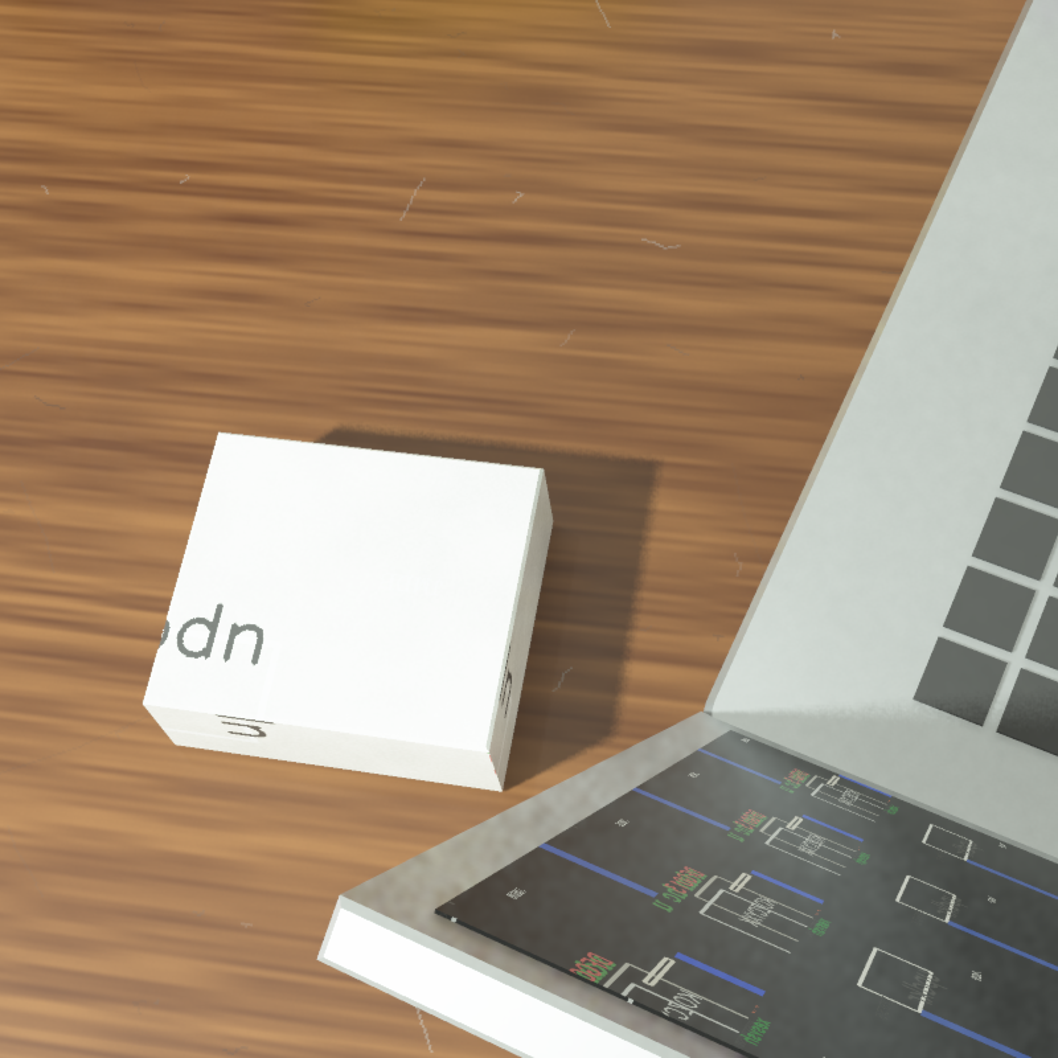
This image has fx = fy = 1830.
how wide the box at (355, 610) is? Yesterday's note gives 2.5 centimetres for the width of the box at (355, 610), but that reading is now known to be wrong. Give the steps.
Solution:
Depth ≈ 41.7 cm
Edge pixels: (178, 580), (531, 631)
Size in pixels = √((531 − 178)² + (631 − 580)²) = 357 px
Actual size = depth × size in pixels ÷ focal length = 41.7 × 357 ÷ 1830 = 8.1 cm
